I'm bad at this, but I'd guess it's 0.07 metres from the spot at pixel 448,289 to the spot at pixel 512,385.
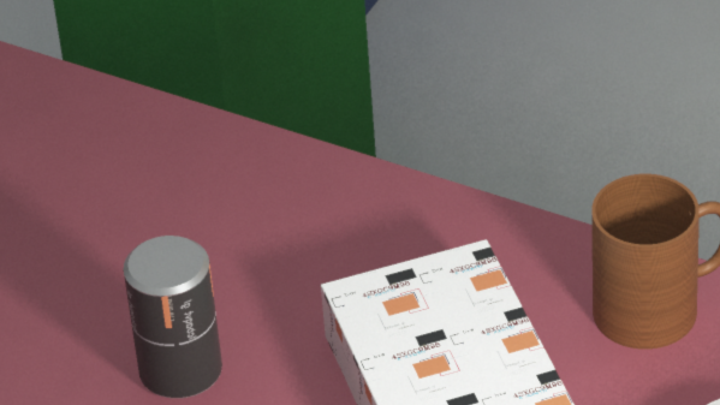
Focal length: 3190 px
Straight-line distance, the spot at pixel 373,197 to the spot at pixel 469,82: 1.42 metres.
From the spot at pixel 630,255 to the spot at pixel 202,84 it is 1.07 metres.
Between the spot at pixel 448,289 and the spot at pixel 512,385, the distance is 0.12 metres.
